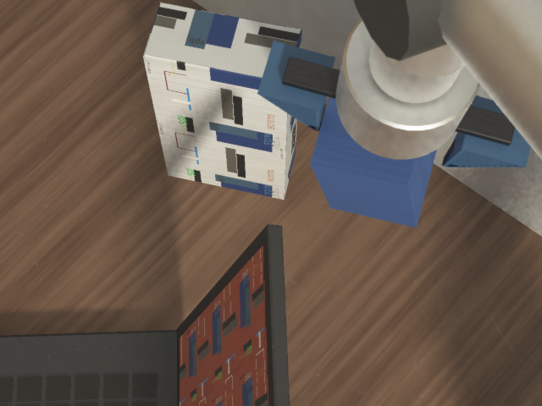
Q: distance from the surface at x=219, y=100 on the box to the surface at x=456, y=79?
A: 205 mm
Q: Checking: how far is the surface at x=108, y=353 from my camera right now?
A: 720 mm
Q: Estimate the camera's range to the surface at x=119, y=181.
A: 782 mm
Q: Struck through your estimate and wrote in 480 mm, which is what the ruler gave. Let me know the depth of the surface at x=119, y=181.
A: 480 mm
